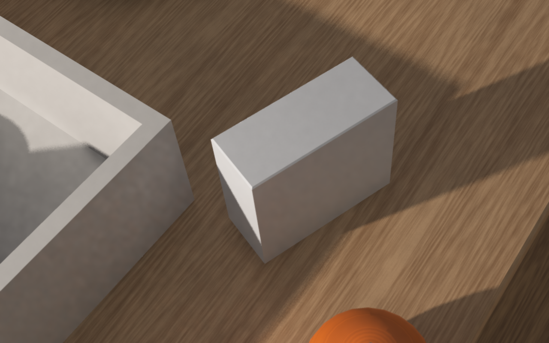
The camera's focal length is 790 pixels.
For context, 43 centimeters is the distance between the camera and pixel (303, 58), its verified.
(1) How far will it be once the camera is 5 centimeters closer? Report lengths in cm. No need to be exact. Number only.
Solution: 38
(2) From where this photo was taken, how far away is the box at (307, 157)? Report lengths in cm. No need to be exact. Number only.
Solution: 32
